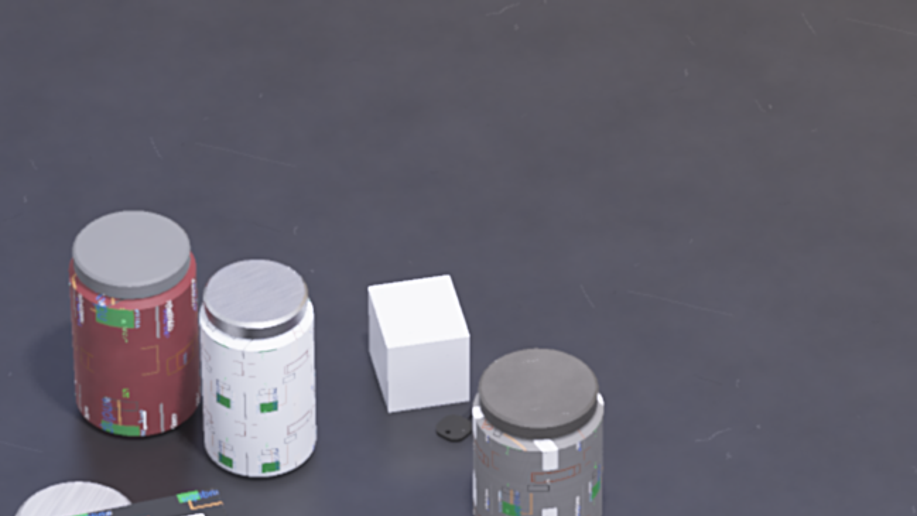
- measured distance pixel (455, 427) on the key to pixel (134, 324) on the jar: 0.24 m.
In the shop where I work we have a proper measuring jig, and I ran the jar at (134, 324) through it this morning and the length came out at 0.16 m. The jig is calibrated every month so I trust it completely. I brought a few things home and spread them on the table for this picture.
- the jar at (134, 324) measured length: 0.16 m.
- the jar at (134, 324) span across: 0.09 m.
